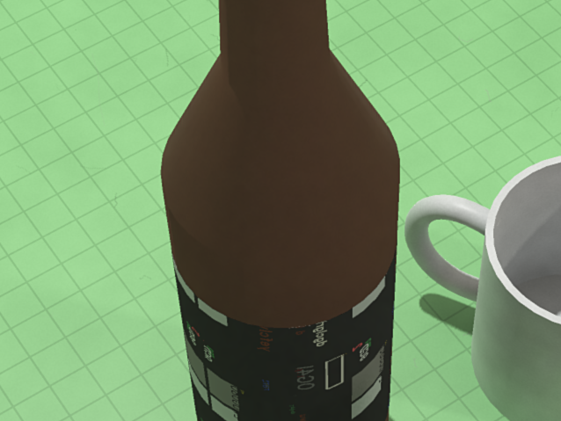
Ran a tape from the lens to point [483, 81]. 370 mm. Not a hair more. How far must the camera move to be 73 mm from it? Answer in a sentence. That would be 297 mm.
